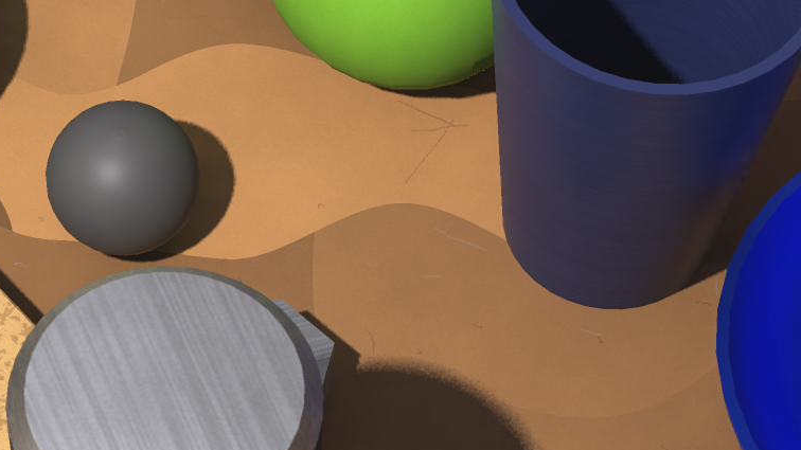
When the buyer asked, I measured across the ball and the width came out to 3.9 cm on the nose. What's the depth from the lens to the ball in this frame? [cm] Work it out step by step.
True size ≈ 3.9 cm, as given
Edge pixels: (46, 178), (199, 178)
Size in pixels = 199 - 46 = 153 px
Focal length ≈ 2930 px
Distance from the camera = focal length × true size / size in pixels = 2930 × 3.9 / 153 = 74.7 cm
